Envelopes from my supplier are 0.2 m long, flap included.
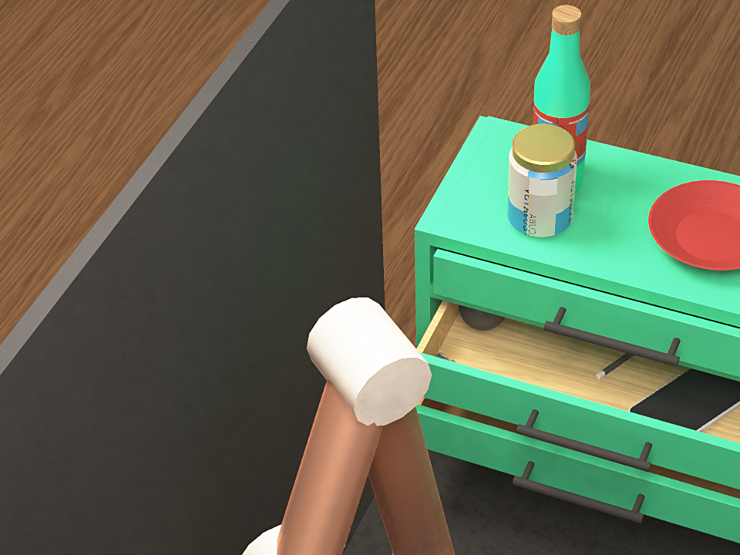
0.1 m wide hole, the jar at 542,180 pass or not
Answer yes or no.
yes
